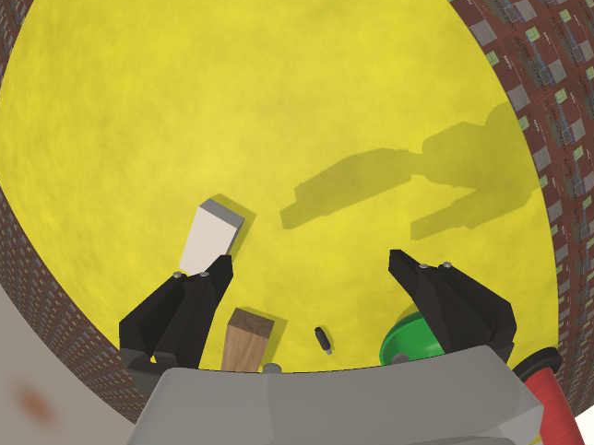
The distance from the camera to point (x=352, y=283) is 8.5 inches.
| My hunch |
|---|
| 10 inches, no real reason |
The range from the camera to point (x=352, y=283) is 8.5 inches.
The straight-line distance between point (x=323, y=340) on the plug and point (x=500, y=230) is 7.3 inches.
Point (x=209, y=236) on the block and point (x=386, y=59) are 7 inches apart.
